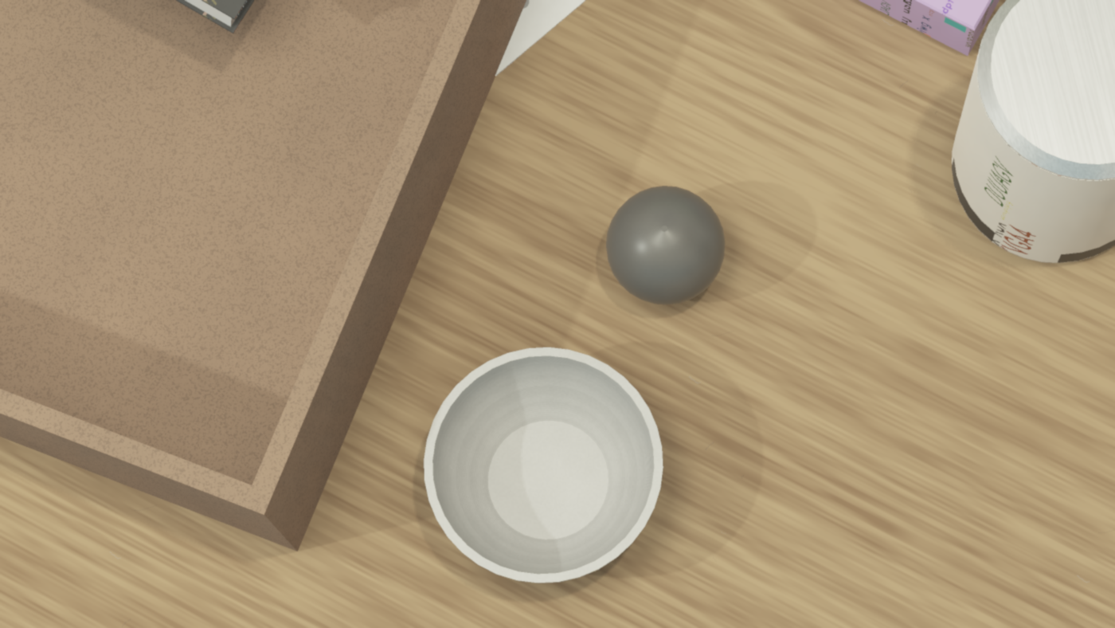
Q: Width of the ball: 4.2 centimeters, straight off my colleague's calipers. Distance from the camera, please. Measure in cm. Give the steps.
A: True size = 4.2 cm (from the question)
Edges: (606, 245), (724, 245)
Apparent size = 724 - 606 = 118 px
Focal length: about 2710 px
Depth = focal length * true size / apparent size = 2710 * 4.2 / 118 = 96.5 cm
